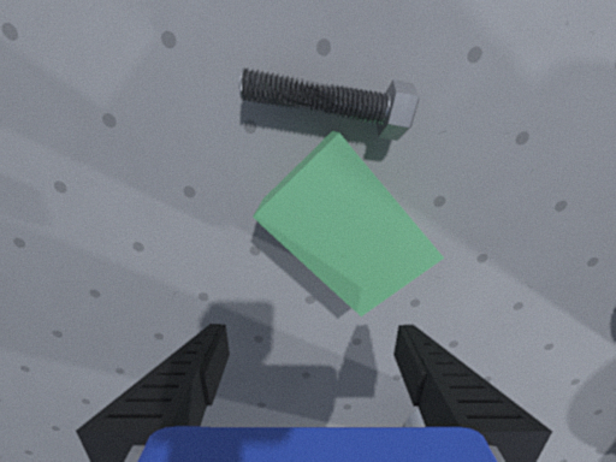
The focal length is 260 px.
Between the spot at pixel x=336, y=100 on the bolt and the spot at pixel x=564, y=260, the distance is 6 in.
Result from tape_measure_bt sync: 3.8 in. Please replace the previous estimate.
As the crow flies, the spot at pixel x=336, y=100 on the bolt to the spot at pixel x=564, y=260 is 3.8 in.
